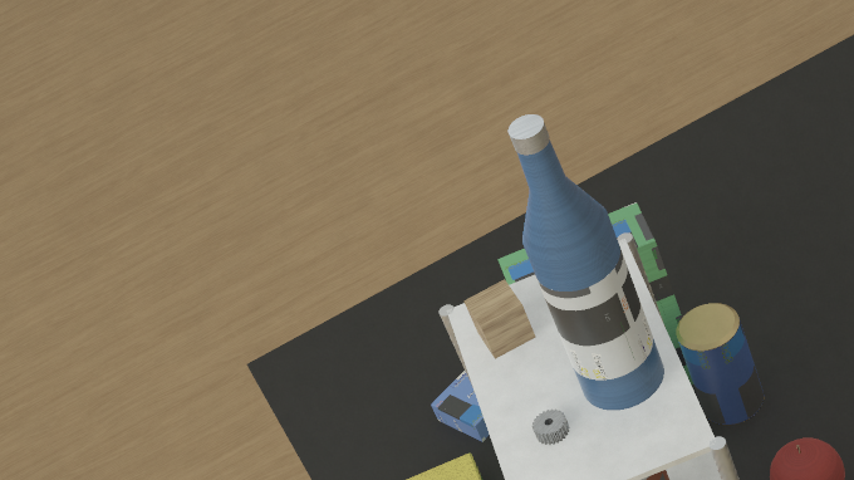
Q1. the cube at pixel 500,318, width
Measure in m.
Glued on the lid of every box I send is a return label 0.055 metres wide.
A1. 0.05 metres wide.

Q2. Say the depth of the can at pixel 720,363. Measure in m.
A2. About 2.36 metres.

